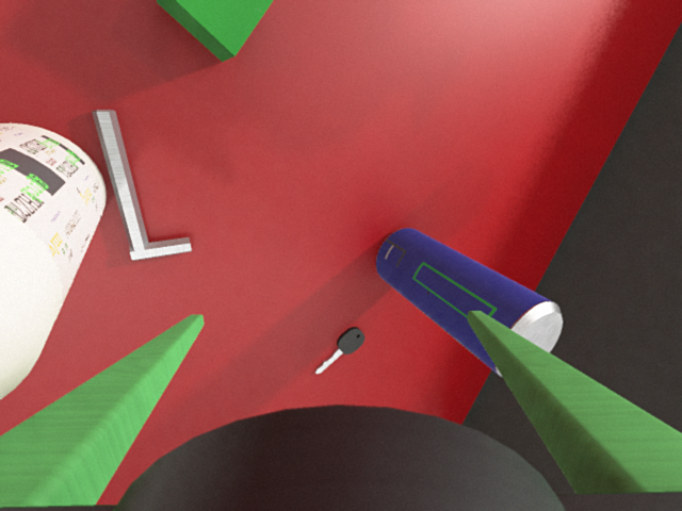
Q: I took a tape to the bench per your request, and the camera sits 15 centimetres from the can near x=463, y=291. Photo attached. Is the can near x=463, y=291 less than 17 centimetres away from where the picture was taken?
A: yes
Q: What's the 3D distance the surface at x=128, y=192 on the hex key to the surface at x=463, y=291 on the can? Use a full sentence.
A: The vector from the surface at x=128, y=192 on the hex key to the surface at x=463, y=291 on the can has a length of 14.6 centimetres.
